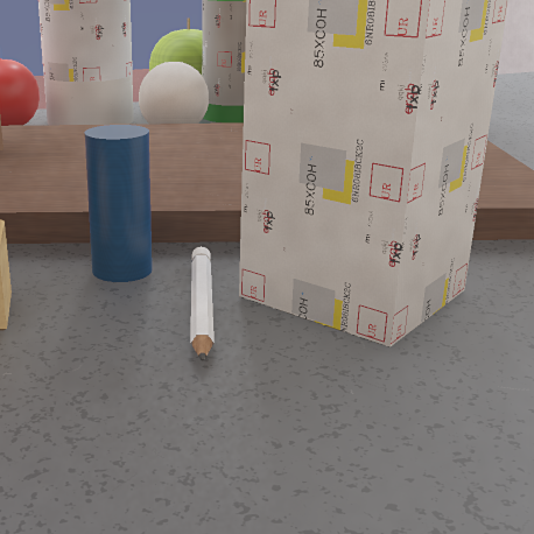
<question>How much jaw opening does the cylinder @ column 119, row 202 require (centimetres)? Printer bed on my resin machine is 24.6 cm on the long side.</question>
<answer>about 2.8 cm</answer>
